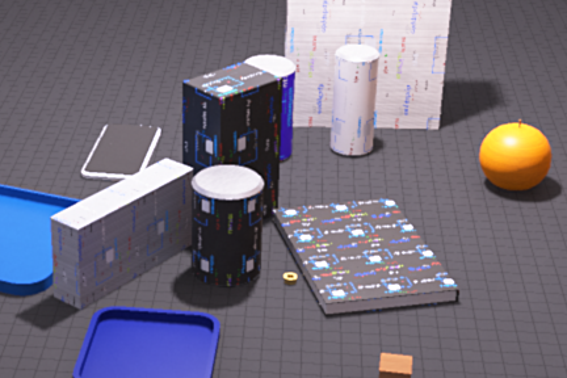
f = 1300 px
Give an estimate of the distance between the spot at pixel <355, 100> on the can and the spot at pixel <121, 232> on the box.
414 millimeters
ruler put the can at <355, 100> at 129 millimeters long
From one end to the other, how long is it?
129 millimeters
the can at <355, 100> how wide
46 millimeters
